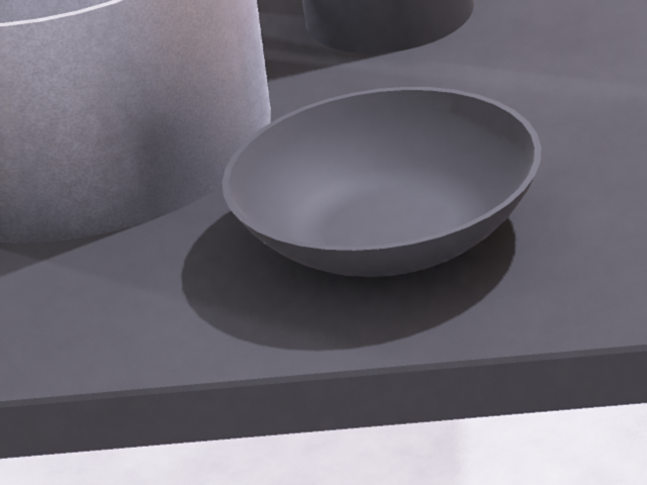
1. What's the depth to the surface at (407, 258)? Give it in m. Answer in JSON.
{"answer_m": 1.26}
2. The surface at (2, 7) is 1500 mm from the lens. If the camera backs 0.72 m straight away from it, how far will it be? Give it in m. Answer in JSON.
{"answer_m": 2.22}
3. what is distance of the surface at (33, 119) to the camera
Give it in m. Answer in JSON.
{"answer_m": 1.32}
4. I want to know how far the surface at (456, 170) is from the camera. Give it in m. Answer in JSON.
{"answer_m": 1.35}
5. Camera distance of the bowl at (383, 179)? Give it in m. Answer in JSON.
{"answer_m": 1.36}
